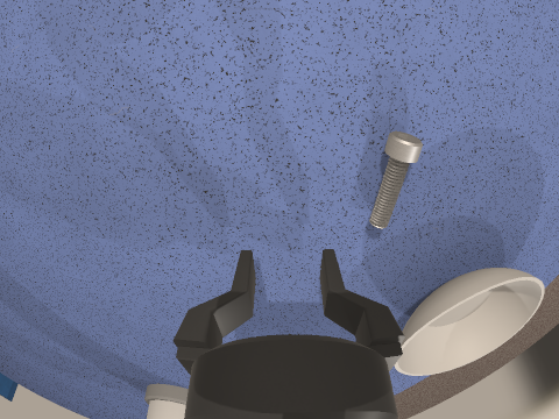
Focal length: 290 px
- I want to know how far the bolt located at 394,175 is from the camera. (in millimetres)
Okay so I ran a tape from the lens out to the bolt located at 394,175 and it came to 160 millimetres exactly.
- 160 millimetres
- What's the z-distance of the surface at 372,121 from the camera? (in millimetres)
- 157 millimetres
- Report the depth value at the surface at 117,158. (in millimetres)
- 170 millimetres
